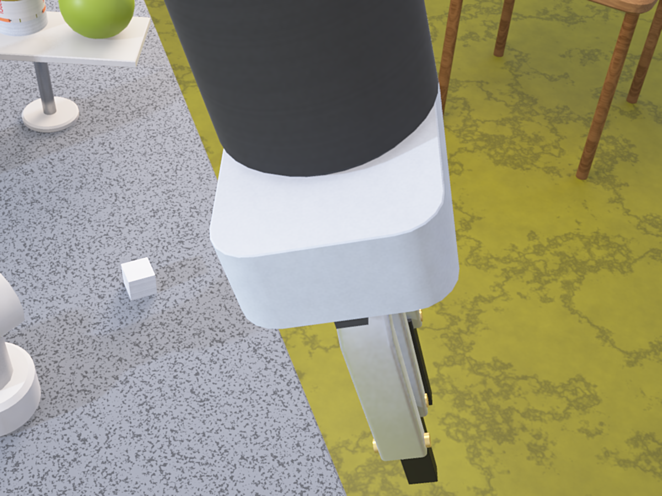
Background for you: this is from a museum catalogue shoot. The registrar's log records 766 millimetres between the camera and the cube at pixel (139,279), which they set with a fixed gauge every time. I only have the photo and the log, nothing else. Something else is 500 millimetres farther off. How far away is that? It works out to 1266 millimetres.
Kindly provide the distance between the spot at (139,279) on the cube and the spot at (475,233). Straight line: 1294 millimetres.
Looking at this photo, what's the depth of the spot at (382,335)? The camera is 241 millimetres from the spot at (382,335).
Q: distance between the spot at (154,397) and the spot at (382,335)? 499 millimetres
